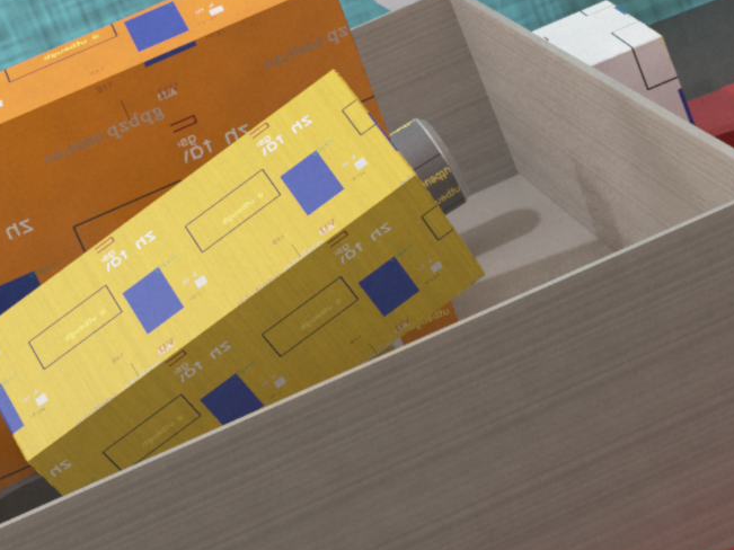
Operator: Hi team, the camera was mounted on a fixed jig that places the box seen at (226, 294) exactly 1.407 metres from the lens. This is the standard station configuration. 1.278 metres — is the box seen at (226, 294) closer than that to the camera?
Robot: no
